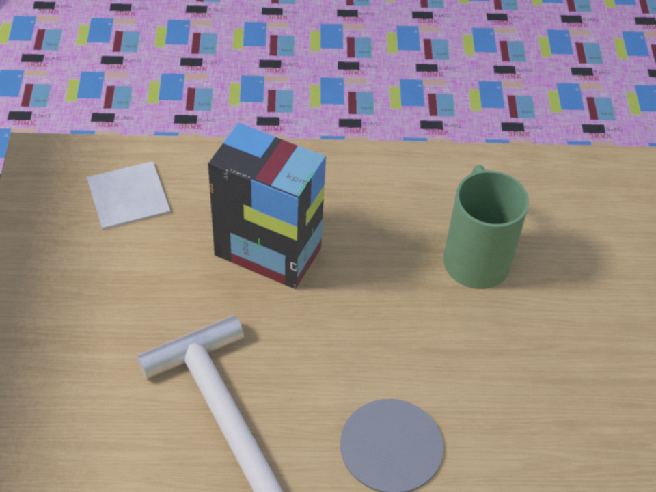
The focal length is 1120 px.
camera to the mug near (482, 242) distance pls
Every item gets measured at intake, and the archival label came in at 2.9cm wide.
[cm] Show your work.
True span ≈ 7.4 cm
Edges: (451, 219), (518, 238)
Apparent span = √((518 - 451)² + (238 - 219)²) = 70 px
Depth = focal length · true span / apparent span = 1120 · 7.4 / 70 = 118.4 cm
